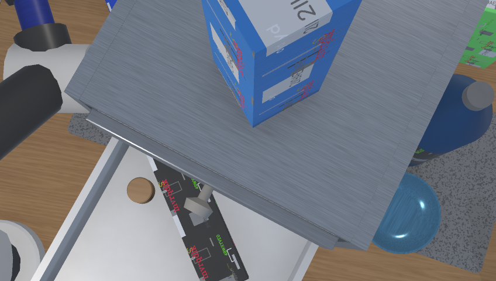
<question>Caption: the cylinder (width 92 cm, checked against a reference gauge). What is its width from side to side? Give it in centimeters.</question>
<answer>That 92 cm doesn't fit this picture. I'd estimate 3 cm.</answer>
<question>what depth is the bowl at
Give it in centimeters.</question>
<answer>Looks like 94.7 cm.</answer>
